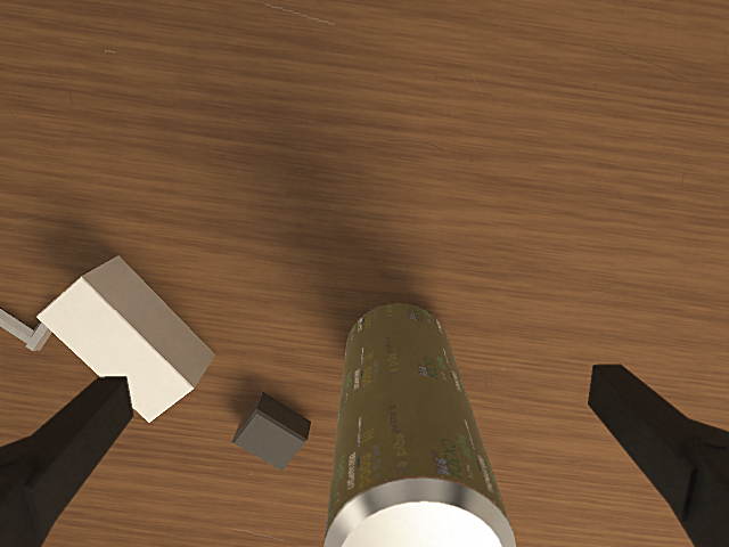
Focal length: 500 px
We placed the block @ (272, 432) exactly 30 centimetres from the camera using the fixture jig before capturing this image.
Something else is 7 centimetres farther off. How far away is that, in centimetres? 37 centimetres
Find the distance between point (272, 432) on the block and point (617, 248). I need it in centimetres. about 23 centimetres
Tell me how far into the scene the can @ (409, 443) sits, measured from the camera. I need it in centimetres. about 17 centimetres
